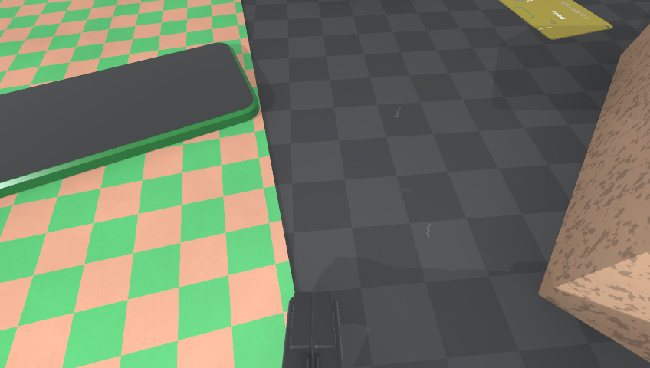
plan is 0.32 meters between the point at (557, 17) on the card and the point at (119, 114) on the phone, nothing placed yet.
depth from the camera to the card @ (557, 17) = 0.21 meters
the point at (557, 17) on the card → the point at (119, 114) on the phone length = 0.3 meters
